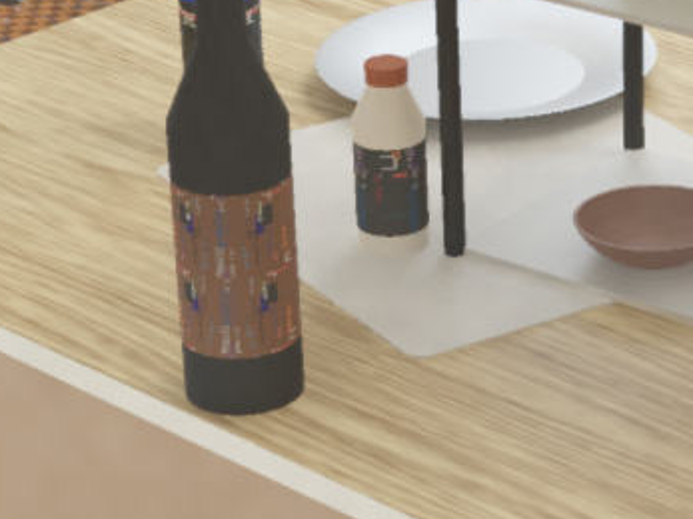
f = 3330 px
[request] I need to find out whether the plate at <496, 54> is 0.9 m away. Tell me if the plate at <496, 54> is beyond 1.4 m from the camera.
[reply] Yes.
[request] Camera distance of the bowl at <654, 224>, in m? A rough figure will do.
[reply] 2.3
